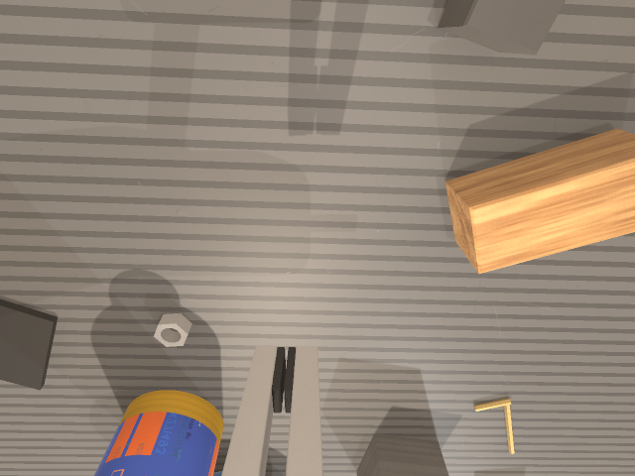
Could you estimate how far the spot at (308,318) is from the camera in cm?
20.1 cm.
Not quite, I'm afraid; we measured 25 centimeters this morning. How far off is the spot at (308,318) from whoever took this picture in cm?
25 cm.
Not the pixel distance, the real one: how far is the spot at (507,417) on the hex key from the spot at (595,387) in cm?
7.2 cm.
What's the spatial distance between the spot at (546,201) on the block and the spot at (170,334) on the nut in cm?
23.7 cm.
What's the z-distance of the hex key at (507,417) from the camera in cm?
30 cm.
